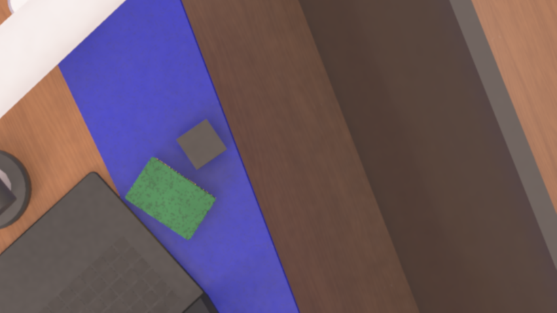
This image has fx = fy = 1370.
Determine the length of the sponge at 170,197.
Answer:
around 10 centimeters
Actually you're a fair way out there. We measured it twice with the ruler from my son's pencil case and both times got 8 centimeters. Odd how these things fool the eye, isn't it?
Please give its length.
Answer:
8 centimeters
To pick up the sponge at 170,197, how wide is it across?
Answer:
around 5 centimeters
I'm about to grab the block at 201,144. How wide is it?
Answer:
around 4 centimeters
